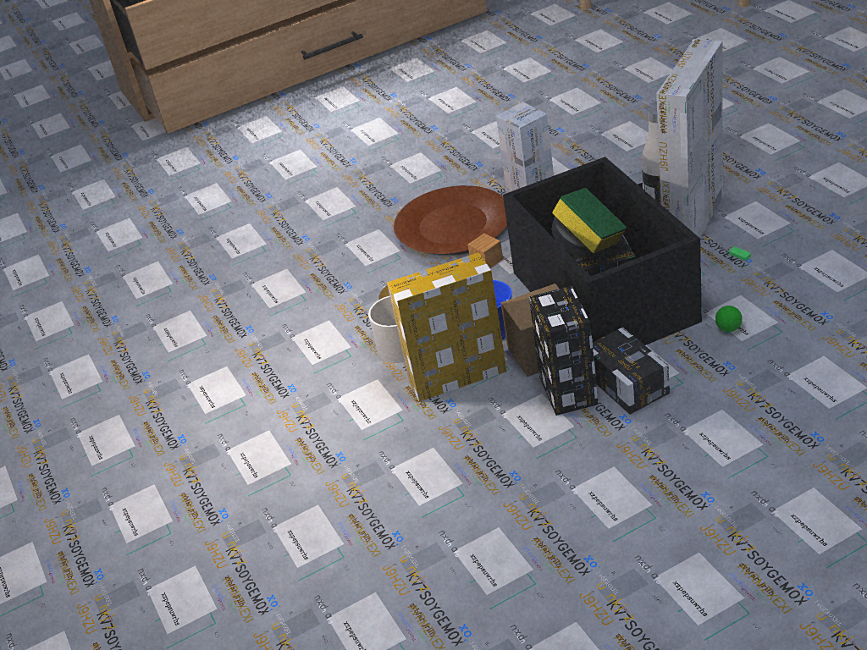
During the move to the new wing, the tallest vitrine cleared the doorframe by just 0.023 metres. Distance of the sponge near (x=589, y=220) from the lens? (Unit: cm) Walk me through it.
Real size ≈ 11.5 cm
Opposite edges: (565, 195), (614, 244)
Apparent size = √((614 − 565)² + (244 − 195)²) = 69 px
Focal length ≈ 1200 px
Depth = focal length × real size / apparent size = 1200 × 11.5 / 69 = 200.0 cm
